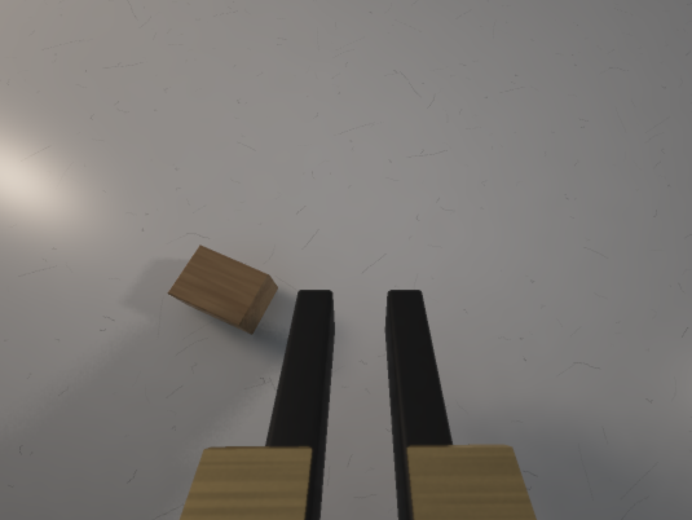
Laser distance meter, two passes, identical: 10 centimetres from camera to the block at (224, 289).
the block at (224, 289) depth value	10 centimetres
